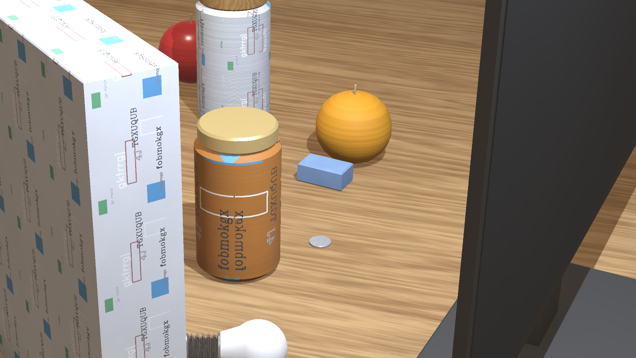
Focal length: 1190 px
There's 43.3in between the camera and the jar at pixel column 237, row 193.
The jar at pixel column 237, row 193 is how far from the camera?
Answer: 43.3in.
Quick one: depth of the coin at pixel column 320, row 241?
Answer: 48in.
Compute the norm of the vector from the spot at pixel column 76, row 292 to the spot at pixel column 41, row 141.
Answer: 4.2in.
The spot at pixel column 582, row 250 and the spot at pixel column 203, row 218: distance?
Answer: 15.5in.
